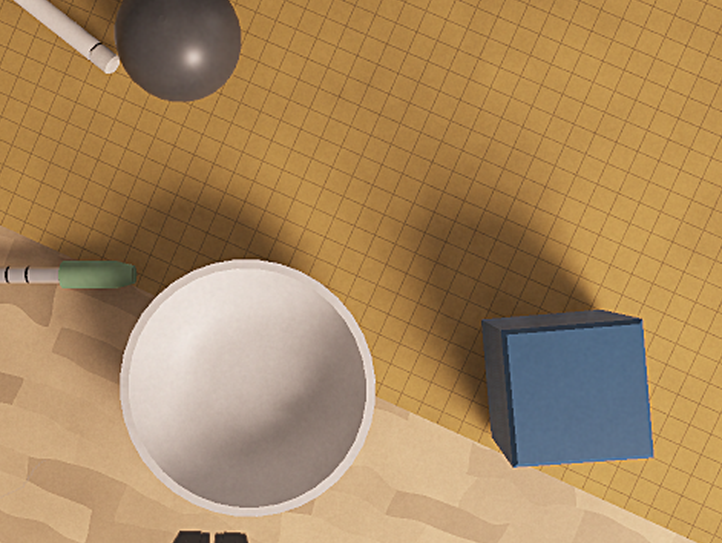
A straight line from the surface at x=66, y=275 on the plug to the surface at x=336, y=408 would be 109 mm long.
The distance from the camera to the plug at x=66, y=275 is 270 mm.
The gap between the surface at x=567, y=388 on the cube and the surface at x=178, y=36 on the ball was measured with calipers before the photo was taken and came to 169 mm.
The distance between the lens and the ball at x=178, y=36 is 245 mm.
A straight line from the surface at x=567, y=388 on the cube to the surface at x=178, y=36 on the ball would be 169 mm long.
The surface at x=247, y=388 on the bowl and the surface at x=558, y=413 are 113 mm apart.
